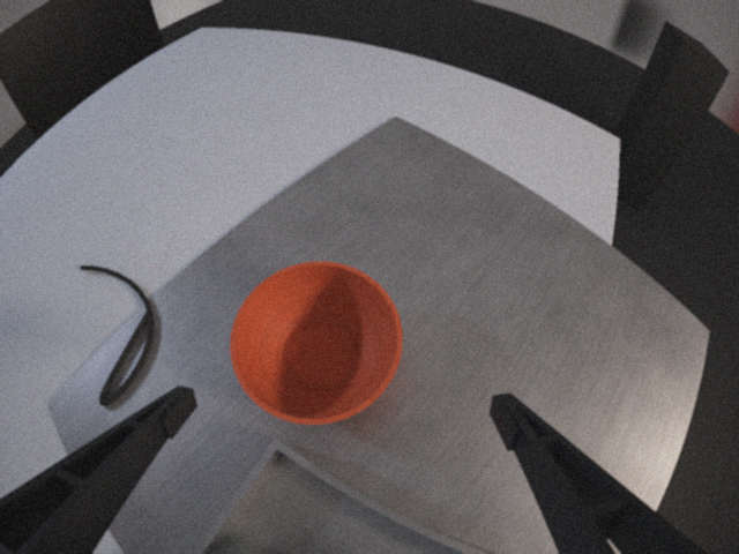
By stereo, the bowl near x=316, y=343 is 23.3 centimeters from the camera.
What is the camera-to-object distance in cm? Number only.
23.3
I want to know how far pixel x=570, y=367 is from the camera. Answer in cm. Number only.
22.4
